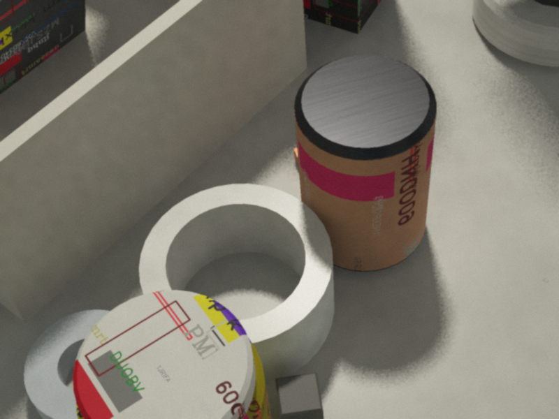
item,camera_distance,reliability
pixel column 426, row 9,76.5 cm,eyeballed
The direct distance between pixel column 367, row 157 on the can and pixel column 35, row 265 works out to 19.8 cm.
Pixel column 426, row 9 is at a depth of 69.1 cm.
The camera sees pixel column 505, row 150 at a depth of 60.6 cm.
